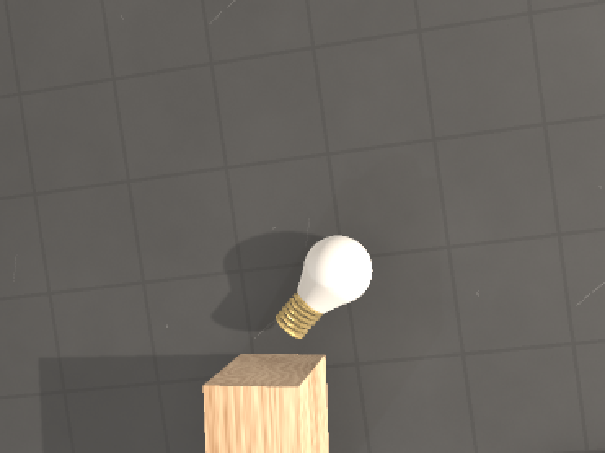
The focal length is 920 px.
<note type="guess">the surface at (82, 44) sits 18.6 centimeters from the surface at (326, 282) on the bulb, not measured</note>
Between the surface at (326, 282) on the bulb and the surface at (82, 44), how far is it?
17.5 centimeters.
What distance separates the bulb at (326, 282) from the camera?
41.9 centimeters.
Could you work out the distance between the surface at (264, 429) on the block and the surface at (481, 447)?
11 centimeters.
